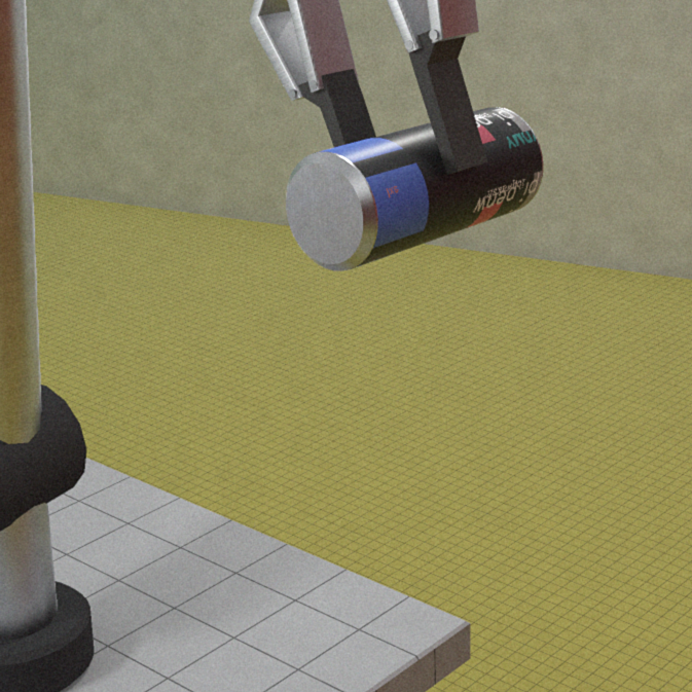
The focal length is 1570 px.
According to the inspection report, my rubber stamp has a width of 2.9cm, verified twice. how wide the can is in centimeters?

5.2cm

